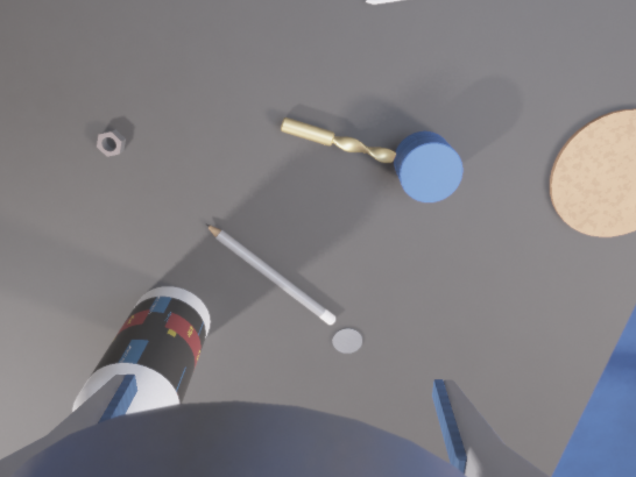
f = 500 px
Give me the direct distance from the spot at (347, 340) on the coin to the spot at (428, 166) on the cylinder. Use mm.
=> 171 mm
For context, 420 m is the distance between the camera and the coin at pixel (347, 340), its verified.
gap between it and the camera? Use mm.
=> About 423 mm, going by the photo. Is 420 m a typo?
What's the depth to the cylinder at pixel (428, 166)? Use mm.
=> 326 mm
